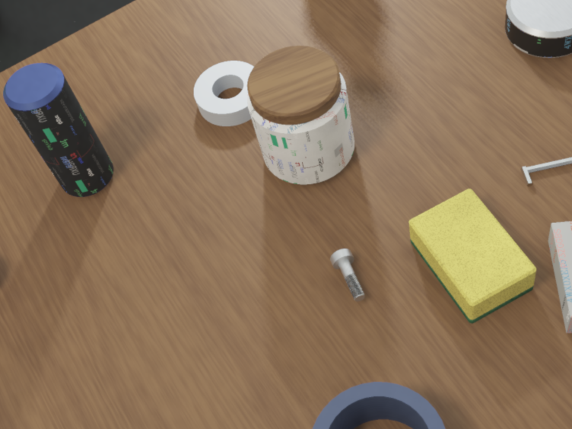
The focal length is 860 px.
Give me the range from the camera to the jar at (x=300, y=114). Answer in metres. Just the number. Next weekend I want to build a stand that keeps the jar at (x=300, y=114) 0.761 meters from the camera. 0.709
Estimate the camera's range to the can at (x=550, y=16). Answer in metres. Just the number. 0.809
